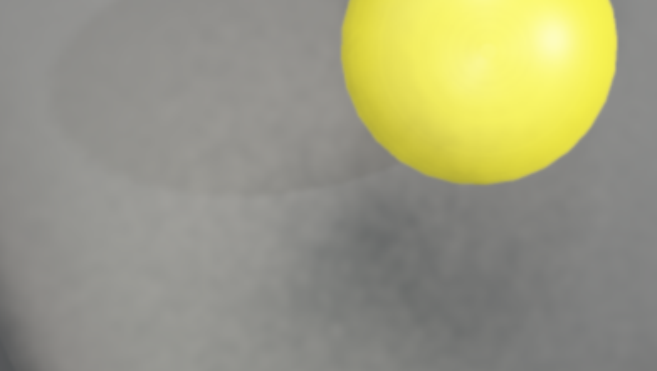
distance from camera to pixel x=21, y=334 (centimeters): 25
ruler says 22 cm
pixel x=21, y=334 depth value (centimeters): 22
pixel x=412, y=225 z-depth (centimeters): 21
